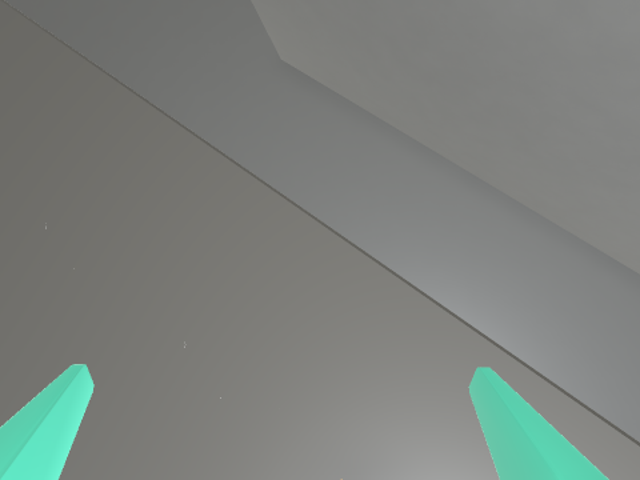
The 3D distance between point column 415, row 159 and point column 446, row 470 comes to 1006 mm.
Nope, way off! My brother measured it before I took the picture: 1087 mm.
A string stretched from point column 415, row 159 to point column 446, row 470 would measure 1087 mm.
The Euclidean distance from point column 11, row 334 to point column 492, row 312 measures 1184 mm.
